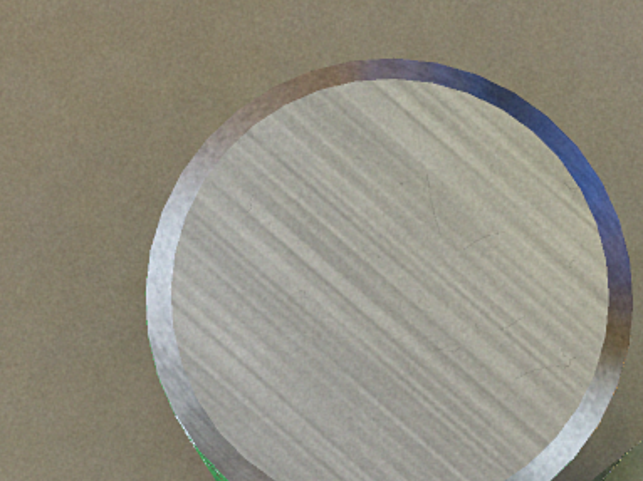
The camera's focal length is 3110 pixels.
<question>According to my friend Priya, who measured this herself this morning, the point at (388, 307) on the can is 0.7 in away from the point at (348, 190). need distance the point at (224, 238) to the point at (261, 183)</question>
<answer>I get 0.4 in.</answer>
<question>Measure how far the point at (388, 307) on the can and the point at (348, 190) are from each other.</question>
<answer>I get 0.7 in.</answer>
